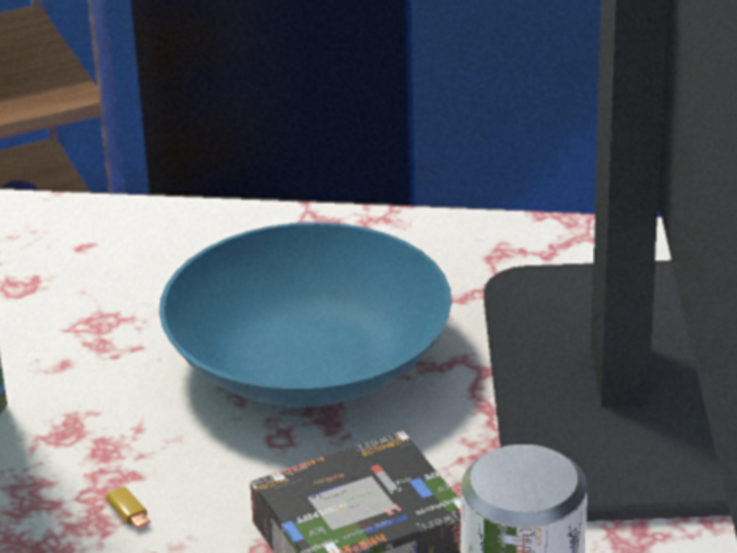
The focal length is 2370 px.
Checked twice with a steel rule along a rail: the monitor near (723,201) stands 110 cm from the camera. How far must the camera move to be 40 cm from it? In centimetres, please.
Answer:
That comes to 70 cm.
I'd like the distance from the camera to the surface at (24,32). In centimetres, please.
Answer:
262.8 cm.
